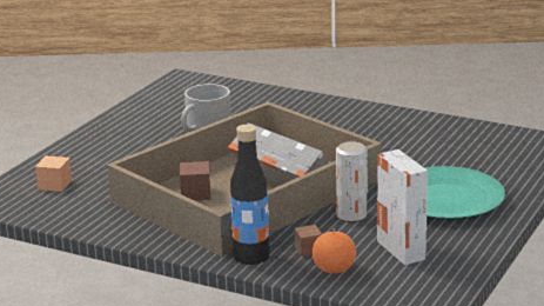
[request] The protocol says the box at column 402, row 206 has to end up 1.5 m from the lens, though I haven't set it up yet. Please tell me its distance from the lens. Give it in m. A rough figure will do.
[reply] Depth: 2.1 m.
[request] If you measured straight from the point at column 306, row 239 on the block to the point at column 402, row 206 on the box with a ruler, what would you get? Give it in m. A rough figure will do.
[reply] That's roughly 0.2 m.
